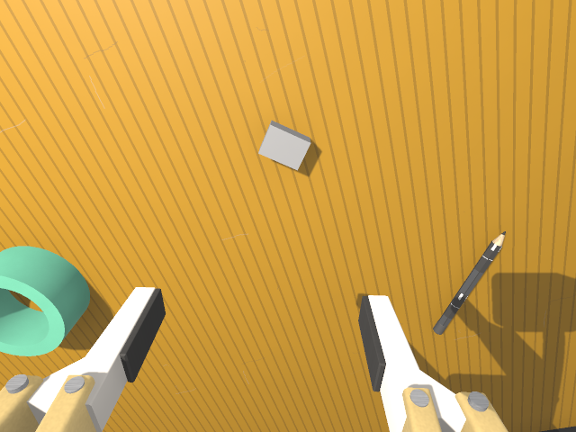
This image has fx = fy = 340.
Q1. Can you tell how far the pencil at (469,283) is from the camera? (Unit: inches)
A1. roughly 14 inches

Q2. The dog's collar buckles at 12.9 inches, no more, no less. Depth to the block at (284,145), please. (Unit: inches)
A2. roughly 11.1 inches

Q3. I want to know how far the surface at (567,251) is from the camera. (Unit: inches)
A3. roughly 13.7 inches

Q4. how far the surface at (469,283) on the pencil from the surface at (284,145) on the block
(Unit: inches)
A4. roughly 9.6 inches

